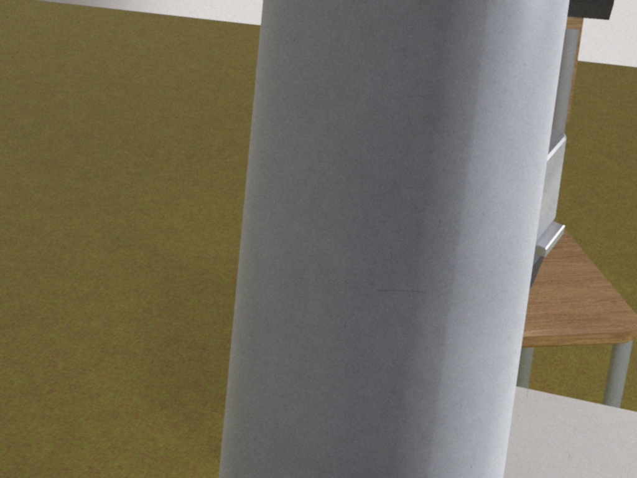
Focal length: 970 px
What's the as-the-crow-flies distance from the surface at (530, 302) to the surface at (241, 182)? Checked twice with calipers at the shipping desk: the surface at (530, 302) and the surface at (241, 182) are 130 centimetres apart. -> 130 centimetres.
